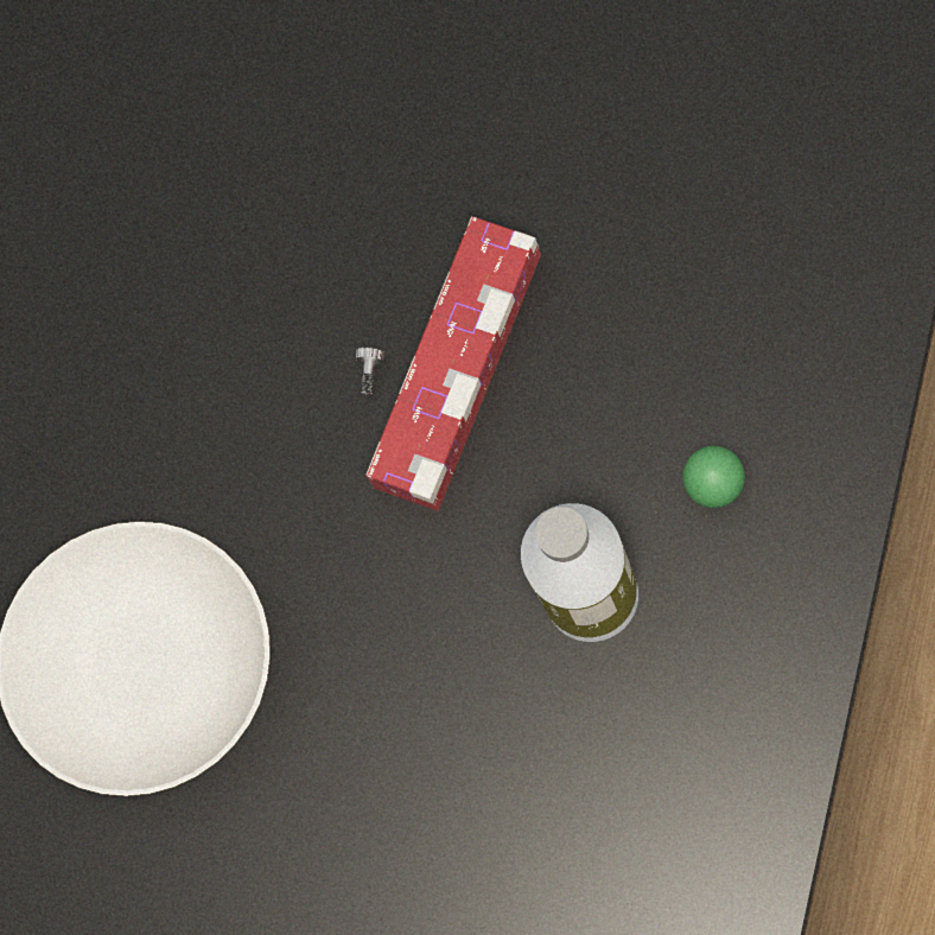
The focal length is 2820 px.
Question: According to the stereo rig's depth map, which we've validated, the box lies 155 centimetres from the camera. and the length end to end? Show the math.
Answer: Distance from the camera ≈ 155.0 cm (your figure)
Edge pixels: (400, 497), (509, 229)
Size in pixels = √((509 - 400)² + (497 - 229)²) = 289 px
True size = distance from the camera × size in pixels / focal length = 155.0 × 289 / 2820 = 15.9 cm
